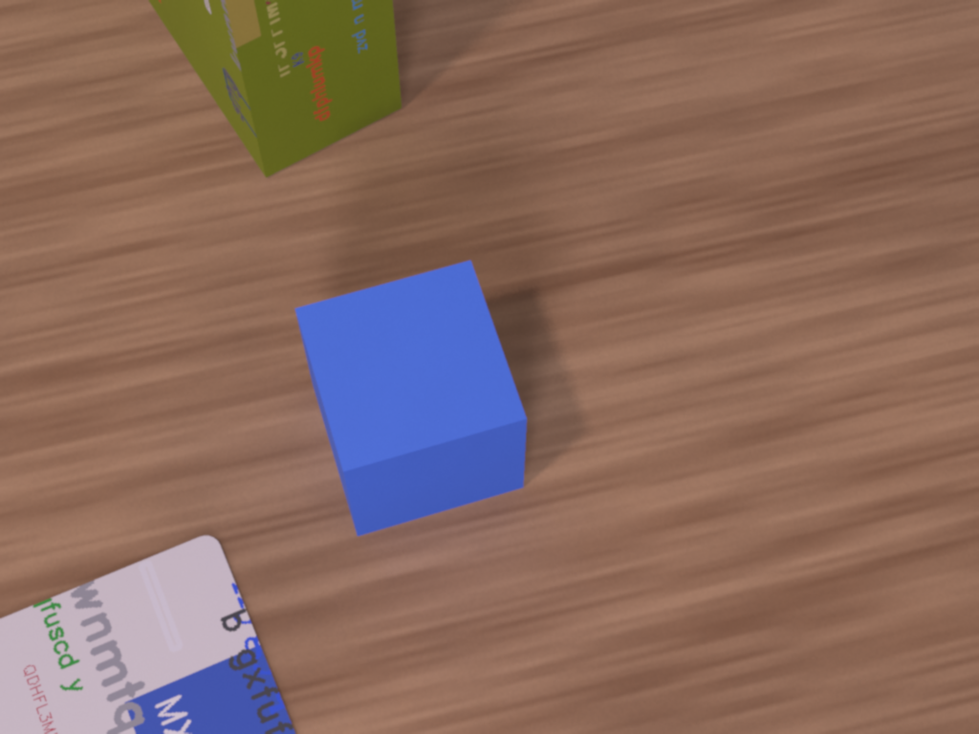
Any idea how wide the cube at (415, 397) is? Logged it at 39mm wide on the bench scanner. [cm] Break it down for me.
Real size = 3.9 cm (as stated)
So the width is 3.9 cm.
